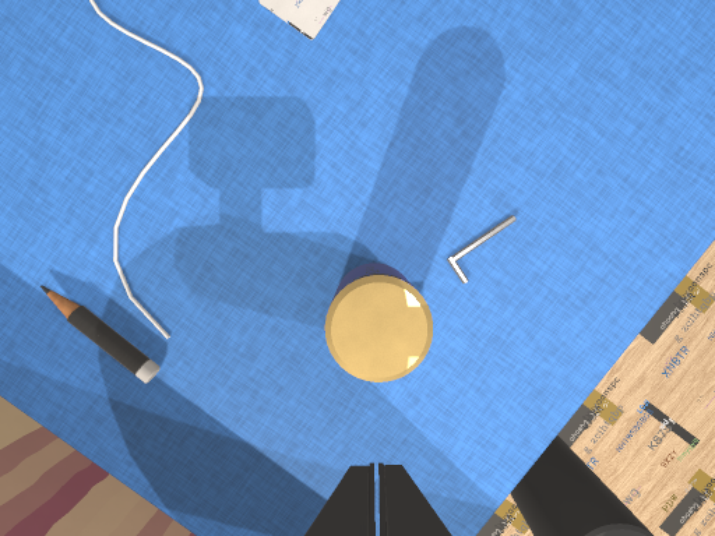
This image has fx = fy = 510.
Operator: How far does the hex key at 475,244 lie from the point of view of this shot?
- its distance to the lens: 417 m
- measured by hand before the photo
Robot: Roughly 417mm. The 417 m figure must have the wrong number or unit.
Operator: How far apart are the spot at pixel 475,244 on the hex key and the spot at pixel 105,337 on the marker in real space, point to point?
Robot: 312mm
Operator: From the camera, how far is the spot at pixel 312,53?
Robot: 411mm
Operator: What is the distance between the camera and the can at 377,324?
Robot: 304mm
